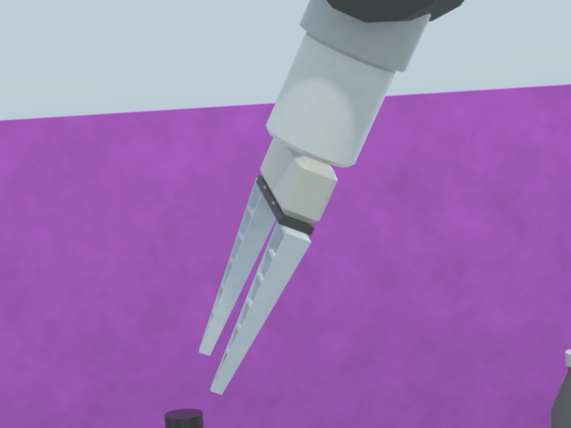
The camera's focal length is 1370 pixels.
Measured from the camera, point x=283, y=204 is 0.858 metres away.
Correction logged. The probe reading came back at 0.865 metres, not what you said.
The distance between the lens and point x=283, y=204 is 0.865 metres.
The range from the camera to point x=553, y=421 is 1.37 metres.
